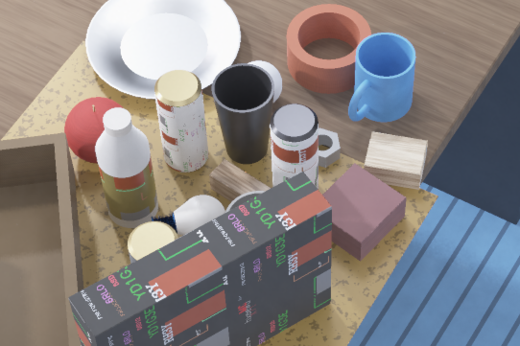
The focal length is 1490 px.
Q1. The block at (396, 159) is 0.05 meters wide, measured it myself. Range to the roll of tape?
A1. Approximately 1.39 meters

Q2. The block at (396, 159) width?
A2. 0.05 meters

